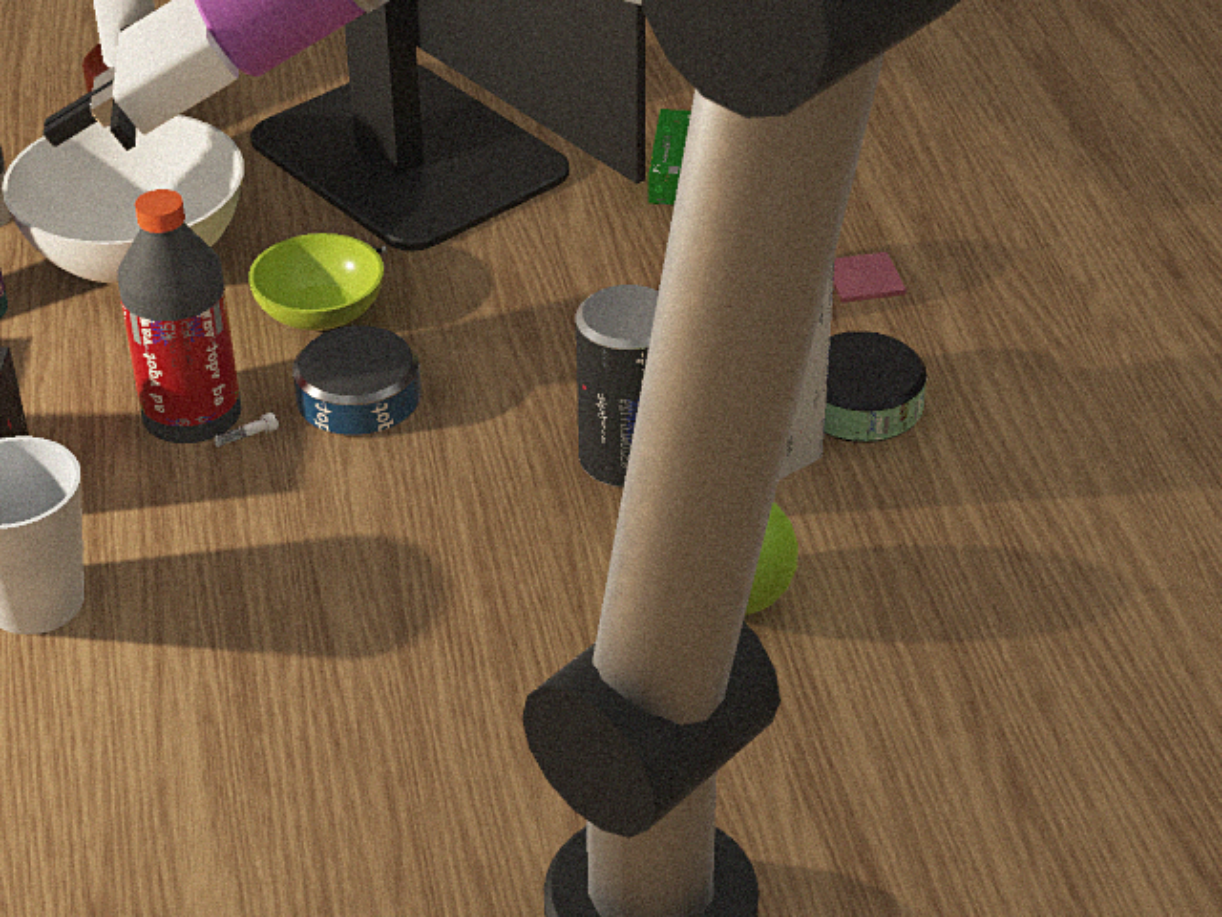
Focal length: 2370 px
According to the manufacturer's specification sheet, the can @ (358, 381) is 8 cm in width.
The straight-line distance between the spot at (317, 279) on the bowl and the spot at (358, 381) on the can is 16 cm.
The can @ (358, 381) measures 8 cm across.
